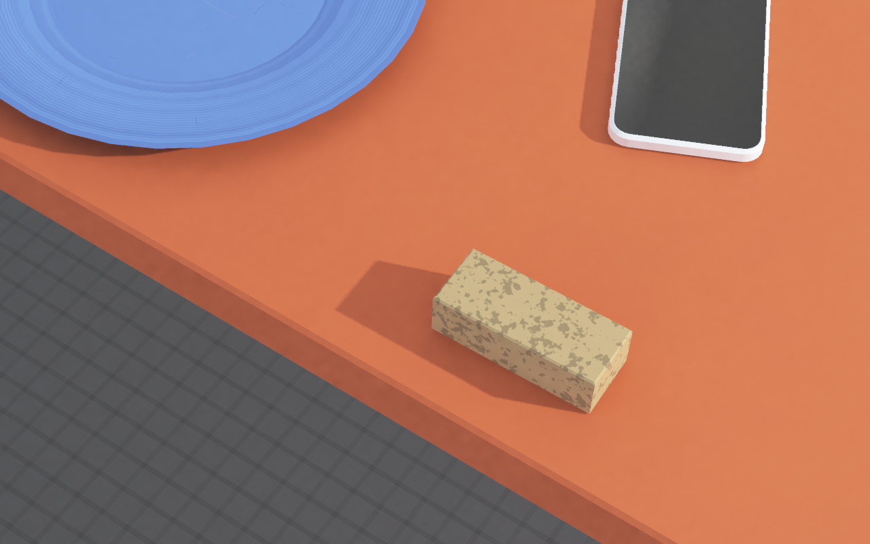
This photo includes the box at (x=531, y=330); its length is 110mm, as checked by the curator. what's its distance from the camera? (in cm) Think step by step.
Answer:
Real size ≈ 11.0 cm (as stated)
Edges: (446, 283), (615, 375)
Size in pixels = √((615 − 446)² + (375 − 283)²) = 192 px
Focal length ≈ 1630 px
Depth = focal length × real size ÷ size in pixels = 1630 × 11.0 ÷ 192 = 93.4 cm
